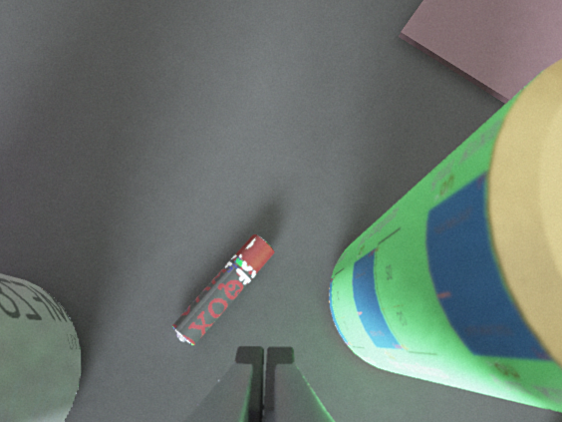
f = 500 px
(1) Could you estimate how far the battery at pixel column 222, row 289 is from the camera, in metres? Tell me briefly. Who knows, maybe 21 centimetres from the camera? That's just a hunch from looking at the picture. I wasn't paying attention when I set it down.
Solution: The camera is separated from the battery at pixel column 222, row 289 by 0.175 metres.
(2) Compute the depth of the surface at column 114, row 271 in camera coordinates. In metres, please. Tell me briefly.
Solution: Measured from the camera, the surface at column 114, row 271 is 0.184 metres away.
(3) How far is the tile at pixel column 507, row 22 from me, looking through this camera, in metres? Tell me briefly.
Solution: The tile at pixel column 507, row 22 sits 0.218 metres from the camera.
